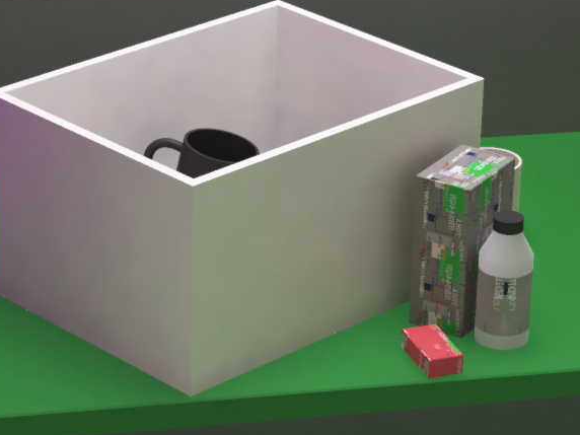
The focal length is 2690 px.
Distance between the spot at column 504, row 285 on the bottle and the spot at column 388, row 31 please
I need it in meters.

0.66m

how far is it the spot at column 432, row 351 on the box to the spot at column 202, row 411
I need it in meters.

0.23m

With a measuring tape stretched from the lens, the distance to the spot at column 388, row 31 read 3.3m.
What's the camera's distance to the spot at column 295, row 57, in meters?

2.98m

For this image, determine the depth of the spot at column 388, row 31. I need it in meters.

3.3m

